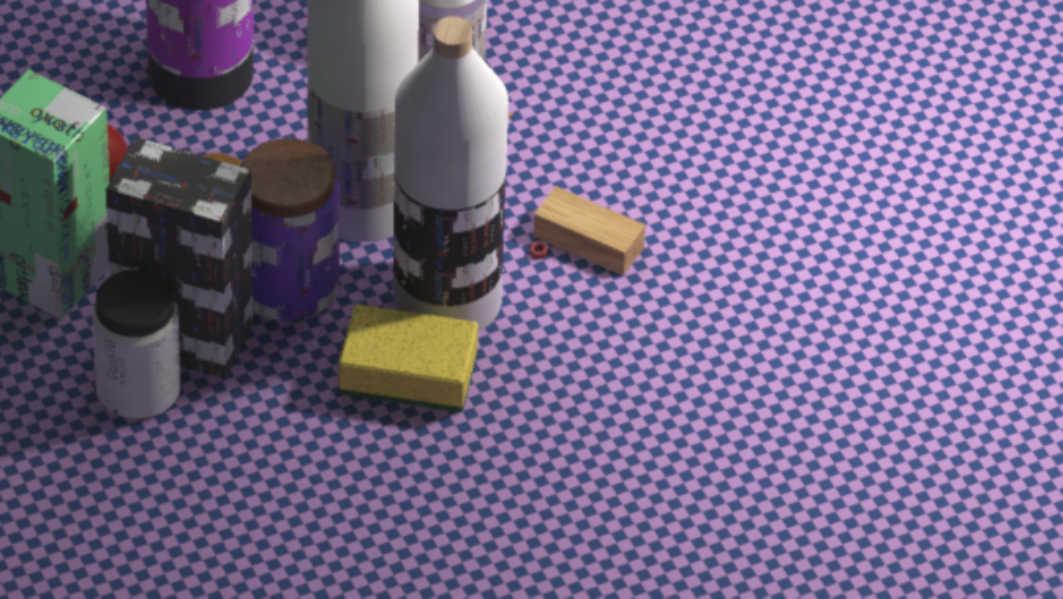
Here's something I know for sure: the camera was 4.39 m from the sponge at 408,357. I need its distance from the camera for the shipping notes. 4.39 m
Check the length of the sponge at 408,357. 0.1 m
